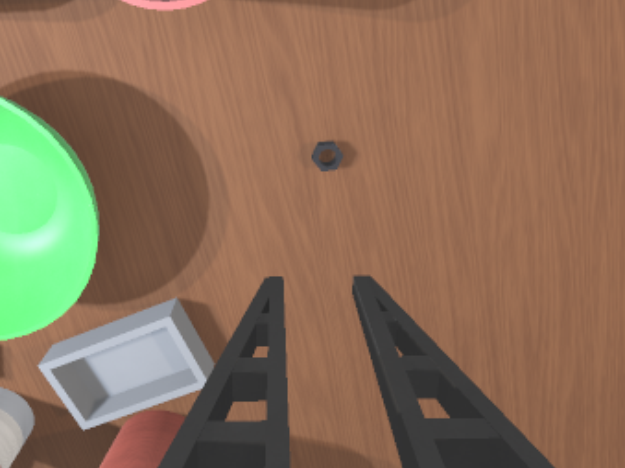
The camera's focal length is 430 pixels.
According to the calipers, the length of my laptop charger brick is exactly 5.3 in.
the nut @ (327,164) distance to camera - 10.1 in
